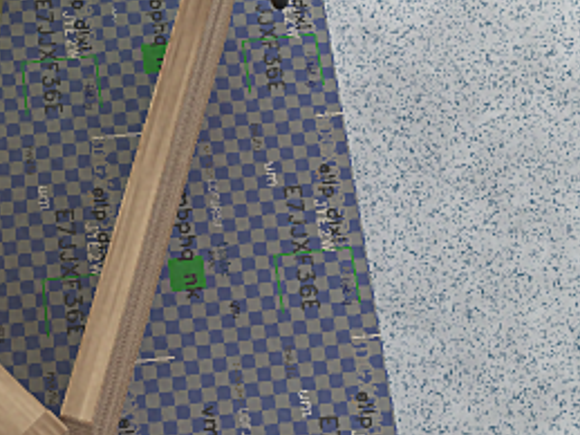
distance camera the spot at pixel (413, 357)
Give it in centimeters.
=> About 169.7cm
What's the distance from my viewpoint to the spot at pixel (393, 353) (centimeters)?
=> About 169.5cm
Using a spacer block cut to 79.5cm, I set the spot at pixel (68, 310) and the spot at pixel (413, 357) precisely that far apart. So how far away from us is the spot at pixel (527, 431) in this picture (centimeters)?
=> About 169.1cm
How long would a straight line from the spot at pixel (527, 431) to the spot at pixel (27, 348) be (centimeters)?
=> About 87.2cm
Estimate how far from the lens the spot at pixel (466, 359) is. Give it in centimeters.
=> About 170.5cm
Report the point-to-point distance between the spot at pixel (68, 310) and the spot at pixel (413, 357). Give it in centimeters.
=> 79.5cm
